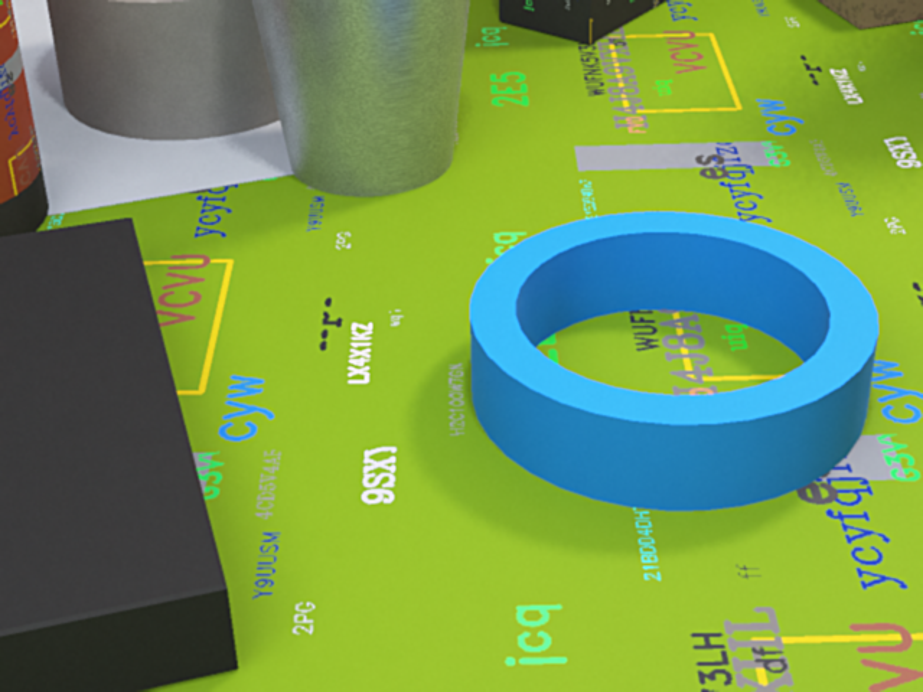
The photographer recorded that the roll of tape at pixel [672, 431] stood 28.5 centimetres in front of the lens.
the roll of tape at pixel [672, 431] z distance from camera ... 28.5 centimetres.
